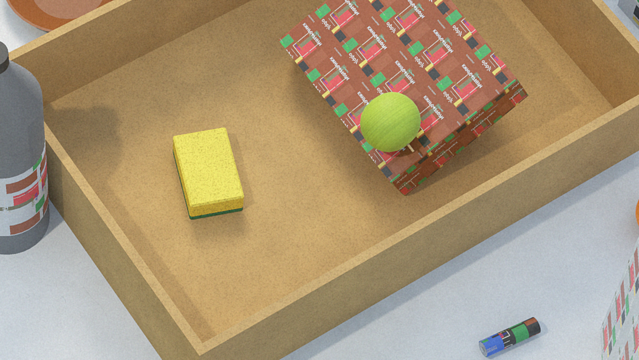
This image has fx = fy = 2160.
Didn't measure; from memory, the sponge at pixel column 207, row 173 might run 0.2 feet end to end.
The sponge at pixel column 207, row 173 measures 0.2 feet across.
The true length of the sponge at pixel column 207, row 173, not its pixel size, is 0.3 feet.
